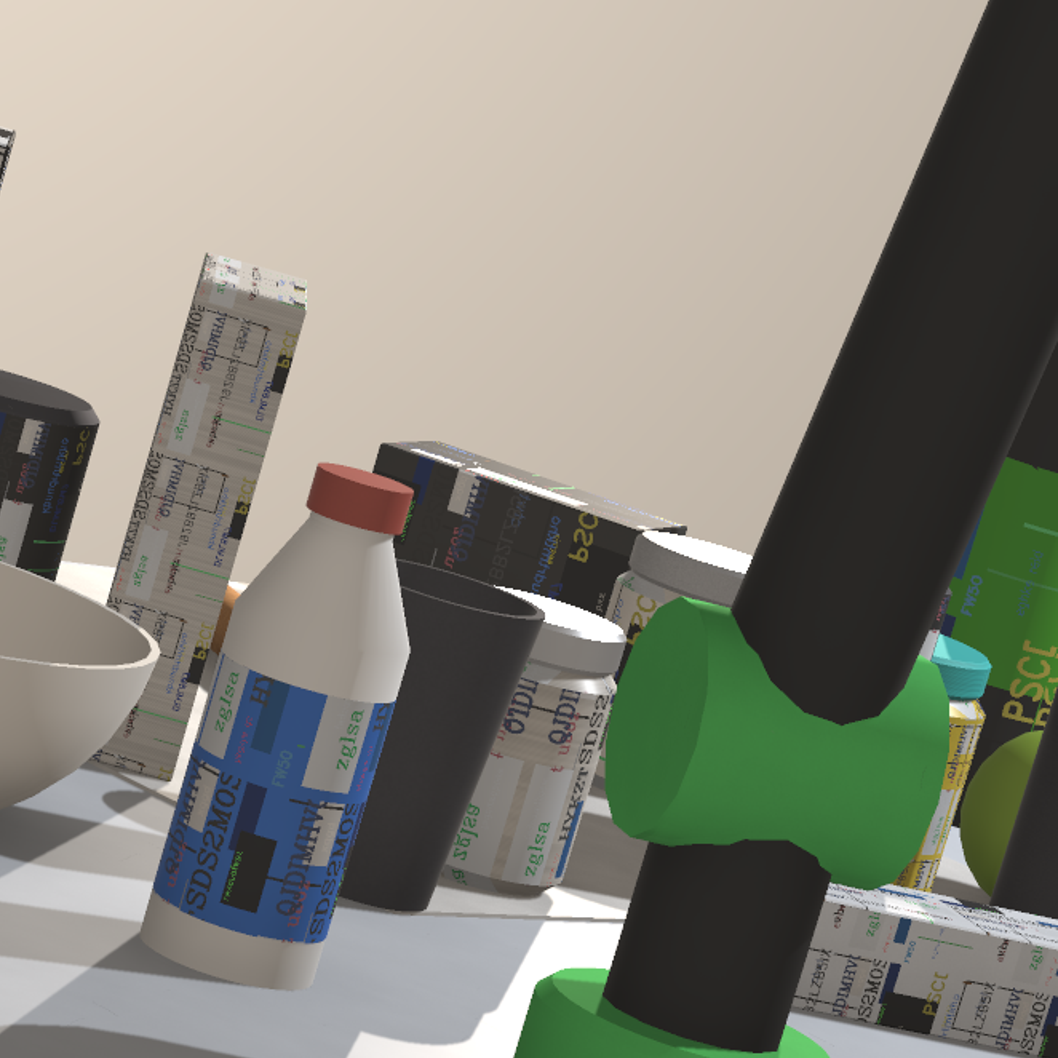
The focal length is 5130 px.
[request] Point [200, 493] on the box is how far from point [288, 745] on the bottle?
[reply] 0.26 m or so.
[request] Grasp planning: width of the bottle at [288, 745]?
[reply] About 0.05 m across.
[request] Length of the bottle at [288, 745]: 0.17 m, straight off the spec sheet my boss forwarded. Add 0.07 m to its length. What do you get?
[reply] That would be 0.24 m.
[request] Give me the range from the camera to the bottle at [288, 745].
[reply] That's 1.65 m.
